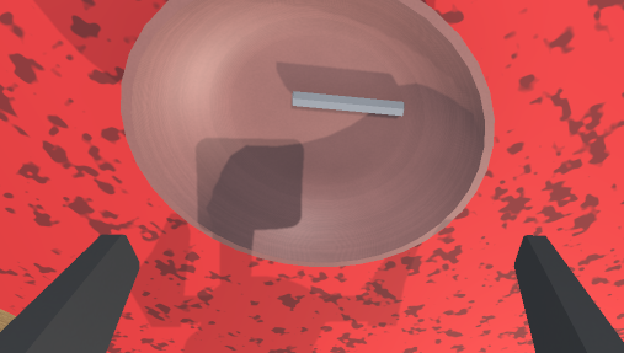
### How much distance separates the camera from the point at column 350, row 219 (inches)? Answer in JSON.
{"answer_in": 7.1}

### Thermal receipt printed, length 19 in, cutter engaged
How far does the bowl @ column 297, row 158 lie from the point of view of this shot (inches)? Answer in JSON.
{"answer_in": 6.8}

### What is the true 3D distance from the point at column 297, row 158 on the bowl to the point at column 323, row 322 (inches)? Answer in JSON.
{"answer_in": 5}

